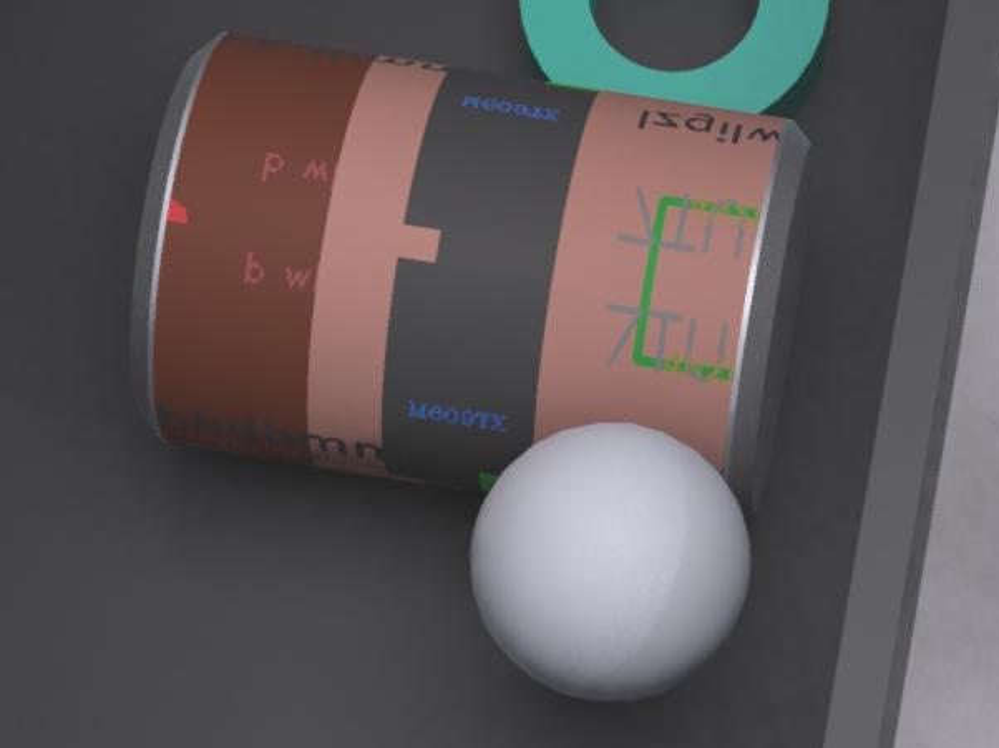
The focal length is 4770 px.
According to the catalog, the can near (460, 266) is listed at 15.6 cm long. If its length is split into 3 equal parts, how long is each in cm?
It works out to 5.2 cm.

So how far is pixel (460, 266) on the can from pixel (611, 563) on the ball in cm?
Straight line: 8.6 cm.

